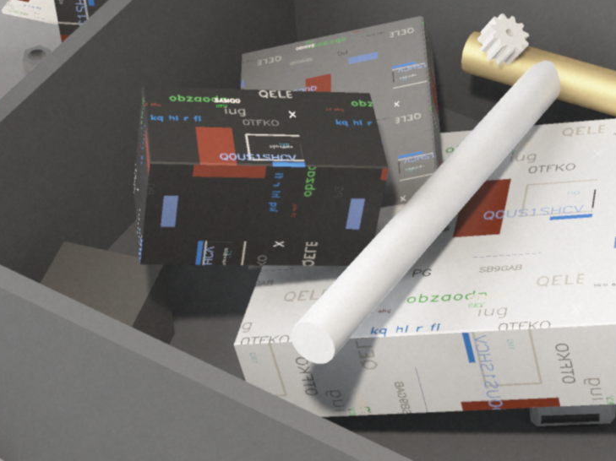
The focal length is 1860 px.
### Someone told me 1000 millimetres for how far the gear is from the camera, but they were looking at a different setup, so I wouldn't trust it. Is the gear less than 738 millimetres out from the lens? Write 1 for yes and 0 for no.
0

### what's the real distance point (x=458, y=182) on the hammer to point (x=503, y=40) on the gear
134 millimetres or so.

